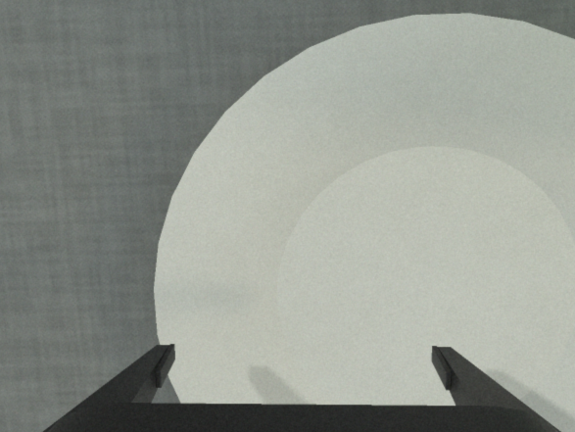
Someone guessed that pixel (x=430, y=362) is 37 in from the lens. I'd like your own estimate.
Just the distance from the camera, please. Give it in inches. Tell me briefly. It's about 7.5 in away.
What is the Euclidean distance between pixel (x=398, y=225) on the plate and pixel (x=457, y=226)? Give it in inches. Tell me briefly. approx 0.7 in
